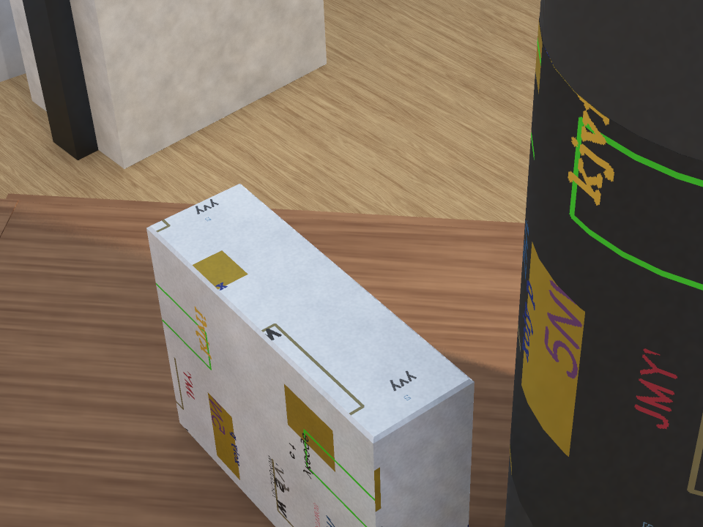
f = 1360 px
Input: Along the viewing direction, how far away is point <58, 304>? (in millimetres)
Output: Roughly 417 millimeters
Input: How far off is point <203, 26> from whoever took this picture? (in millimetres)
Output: Roughly 2571 millimeters
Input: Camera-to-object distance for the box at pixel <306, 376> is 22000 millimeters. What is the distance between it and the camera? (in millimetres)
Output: It looks closer to 292 millimeters, so I'd double-check that 22000 millimeters.
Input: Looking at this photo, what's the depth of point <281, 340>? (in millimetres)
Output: Roughly 299 millimeters
